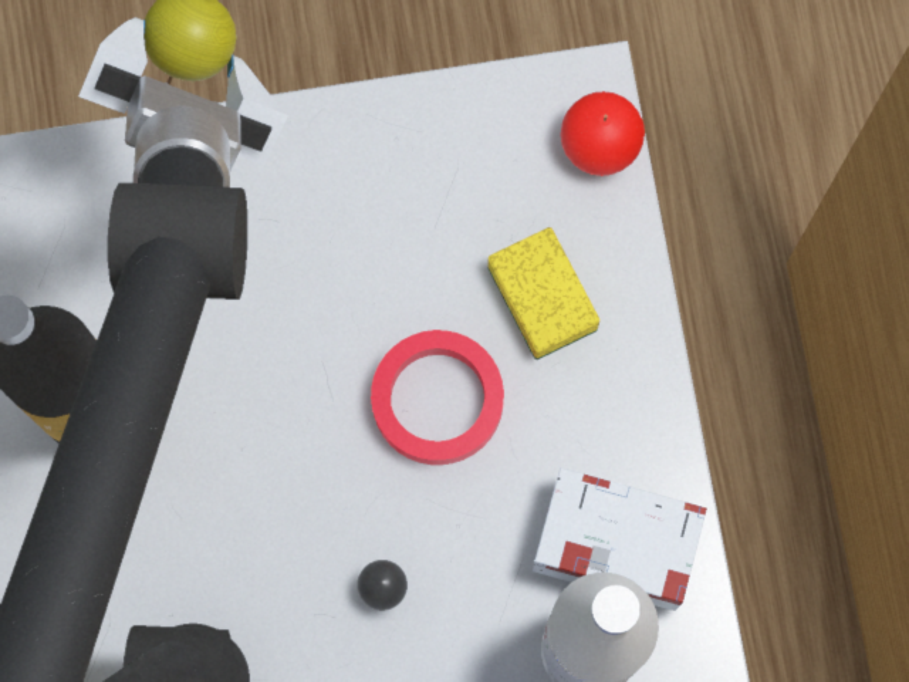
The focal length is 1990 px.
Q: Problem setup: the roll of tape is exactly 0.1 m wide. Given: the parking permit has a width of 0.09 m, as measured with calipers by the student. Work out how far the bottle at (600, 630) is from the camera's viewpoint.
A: 1.23 m
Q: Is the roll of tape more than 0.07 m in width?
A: Yes
